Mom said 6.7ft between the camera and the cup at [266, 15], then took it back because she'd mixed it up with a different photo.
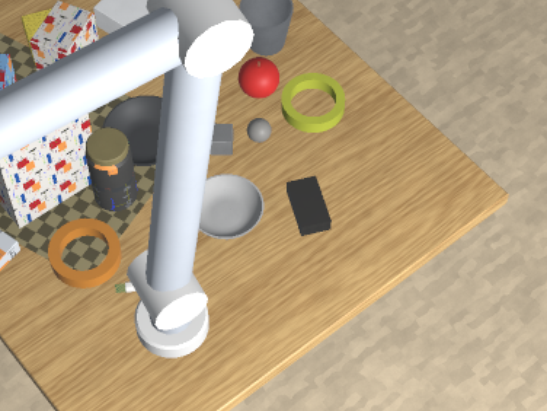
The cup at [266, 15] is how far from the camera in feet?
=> 7.1ft.
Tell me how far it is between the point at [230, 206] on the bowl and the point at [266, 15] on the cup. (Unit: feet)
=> 1.2ft.
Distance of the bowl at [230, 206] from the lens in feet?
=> 6.6ft.
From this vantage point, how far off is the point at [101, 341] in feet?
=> 6.2ft.
